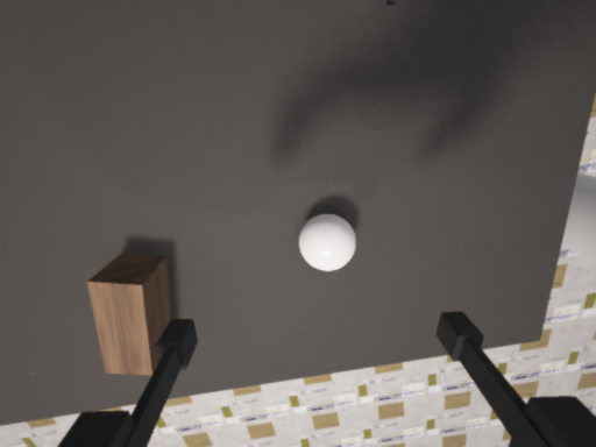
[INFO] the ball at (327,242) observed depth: 21.5 cm.
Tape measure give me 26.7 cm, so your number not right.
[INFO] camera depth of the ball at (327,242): 26.7 cm.
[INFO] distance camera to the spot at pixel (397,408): 191.6 cm.
